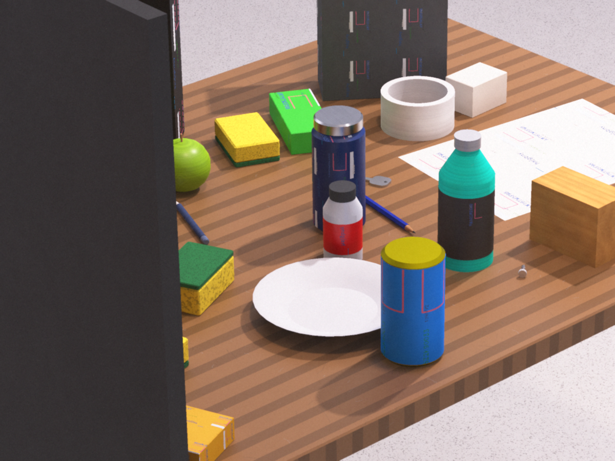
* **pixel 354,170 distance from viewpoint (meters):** 2.5
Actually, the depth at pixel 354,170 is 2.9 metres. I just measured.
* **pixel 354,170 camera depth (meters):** 2.9
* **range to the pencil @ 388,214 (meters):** 3
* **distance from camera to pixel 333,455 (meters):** 2.5
